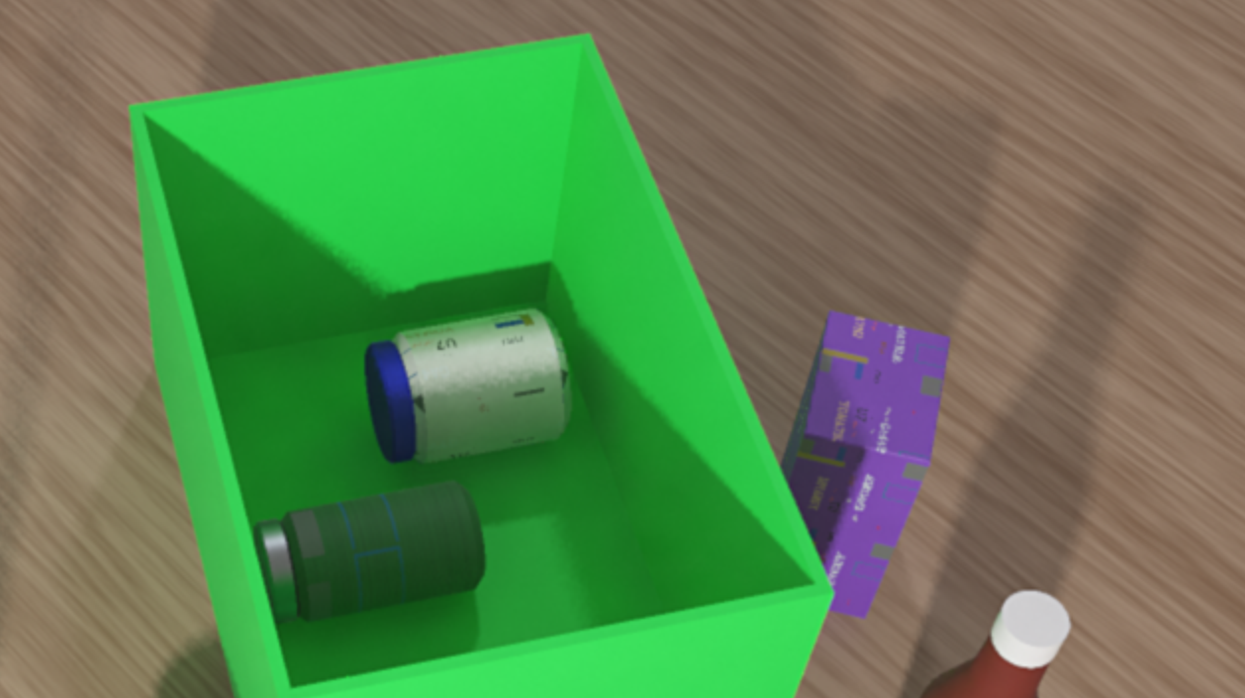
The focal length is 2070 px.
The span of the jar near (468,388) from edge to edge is 3 inches.
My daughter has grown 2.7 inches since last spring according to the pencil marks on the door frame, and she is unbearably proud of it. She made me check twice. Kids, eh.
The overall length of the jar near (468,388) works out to 4.6 inches.
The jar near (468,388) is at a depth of 47.2 inches.
